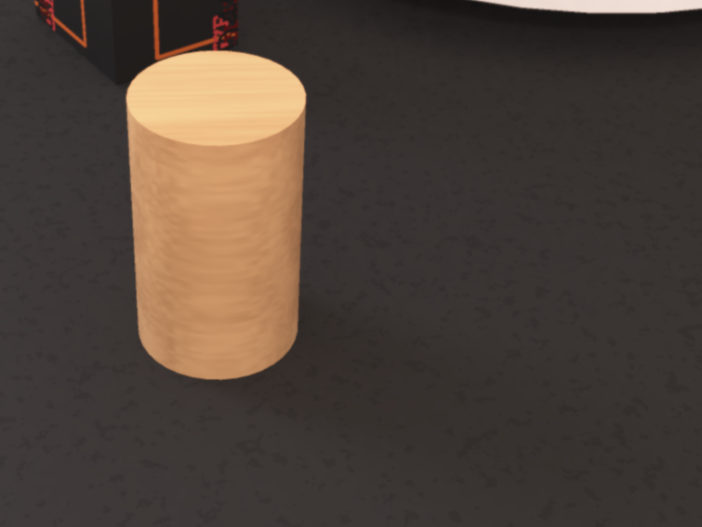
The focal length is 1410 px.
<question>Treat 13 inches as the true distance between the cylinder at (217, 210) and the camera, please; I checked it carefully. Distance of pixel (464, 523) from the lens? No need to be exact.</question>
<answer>13 inches from the camera.</answer>
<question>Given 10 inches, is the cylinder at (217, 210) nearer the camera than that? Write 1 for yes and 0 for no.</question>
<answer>0</answer>
